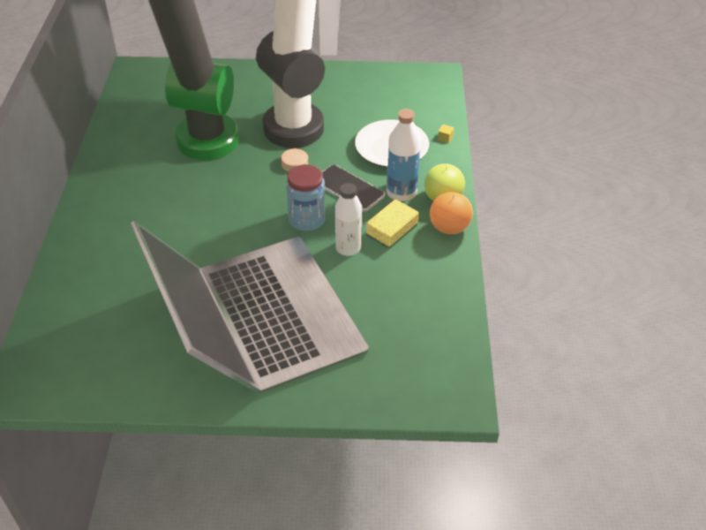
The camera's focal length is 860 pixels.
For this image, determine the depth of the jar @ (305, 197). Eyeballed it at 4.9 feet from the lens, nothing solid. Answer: 5.4 feet.
